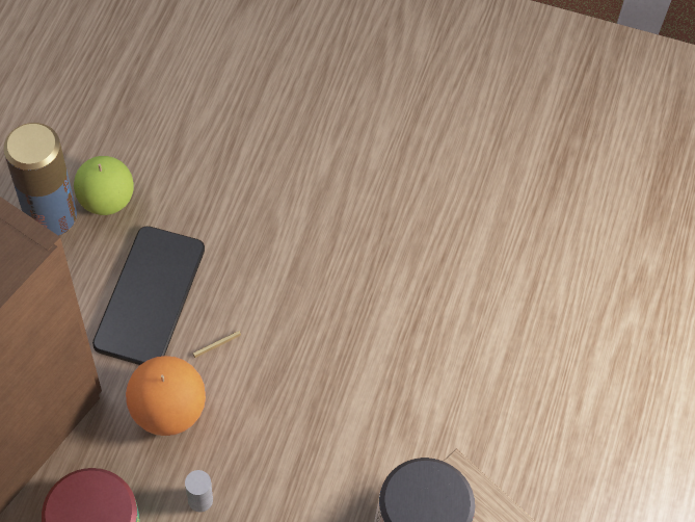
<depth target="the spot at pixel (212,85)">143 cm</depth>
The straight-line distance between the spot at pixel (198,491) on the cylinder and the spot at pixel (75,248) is 30 cm.
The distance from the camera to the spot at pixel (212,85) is 143 cm.
